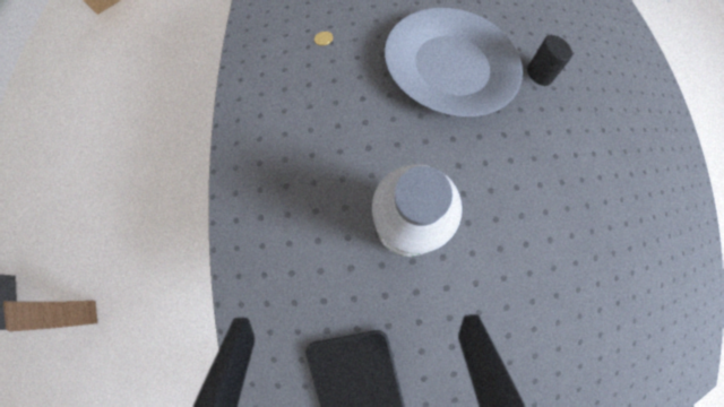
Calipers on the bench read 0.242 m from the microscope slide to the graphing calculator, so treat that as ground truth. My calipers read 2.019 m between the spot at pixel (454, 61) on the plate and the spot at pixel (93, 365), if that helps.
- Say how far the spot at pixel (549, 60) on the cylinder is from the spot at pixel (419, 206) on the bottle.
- 0.233 m
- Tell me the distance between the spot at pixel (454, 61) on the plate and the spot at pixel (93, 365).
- 2.019 m
